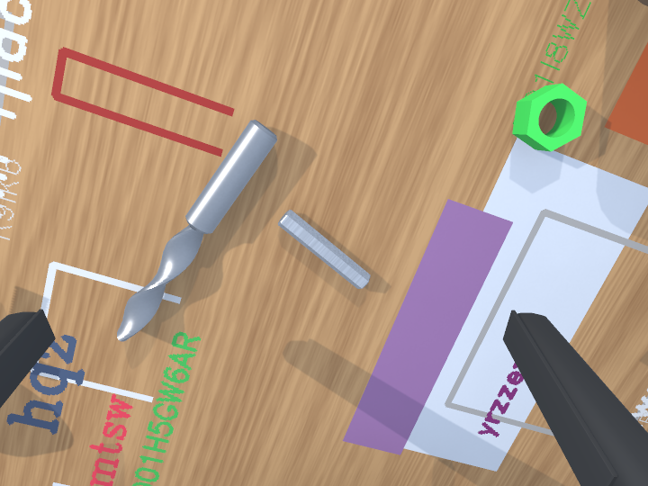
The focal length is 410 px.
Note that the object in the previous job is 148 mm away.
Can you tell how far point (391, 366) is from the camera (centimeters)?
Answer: About 14.5 centimetres.
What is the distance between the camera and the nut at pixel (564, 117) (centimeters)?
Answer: 12 centimetres.
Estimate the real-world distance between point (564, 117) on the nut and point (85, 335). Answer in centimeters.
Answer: About 16.4 centimetres, straight-line.
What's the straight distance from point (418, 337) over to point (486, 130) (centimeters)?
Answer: It comes to 7.1 centimetres.
